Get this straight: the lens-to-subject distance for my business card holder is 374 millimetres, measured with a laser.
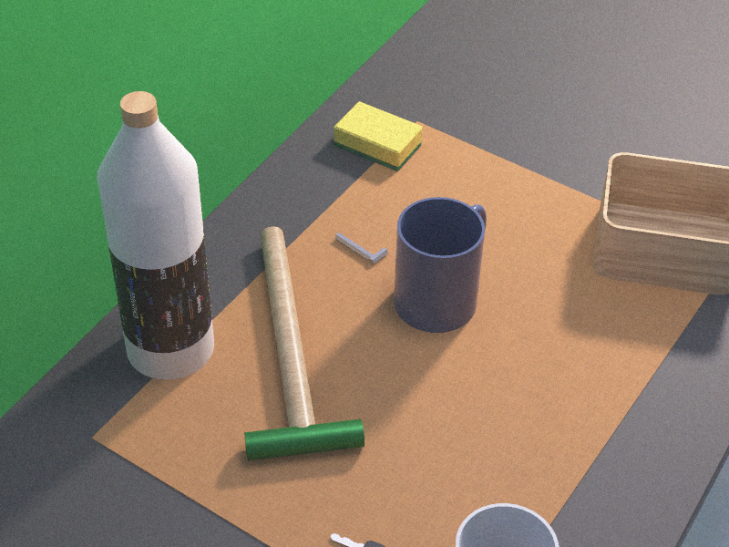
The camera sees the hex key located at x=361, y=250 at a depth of 1441 millimetres.
